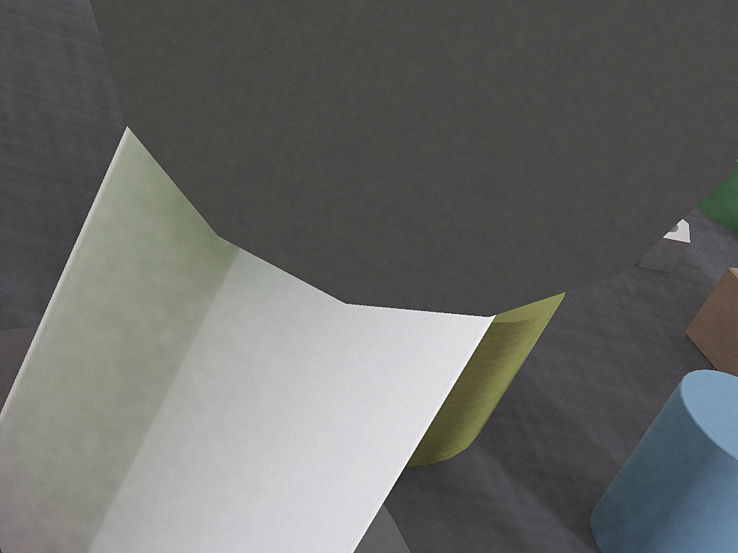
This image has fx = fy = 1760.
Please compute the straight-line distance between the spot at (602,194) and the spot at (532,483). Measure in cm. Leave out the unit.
24.1

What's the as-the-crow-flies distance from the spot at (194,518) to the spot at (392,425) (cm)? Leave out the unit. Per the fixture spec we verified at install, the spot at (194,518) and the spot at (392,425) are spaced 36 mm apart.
3.6

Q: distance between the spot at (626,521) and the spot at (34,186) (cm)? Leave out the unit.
18.2

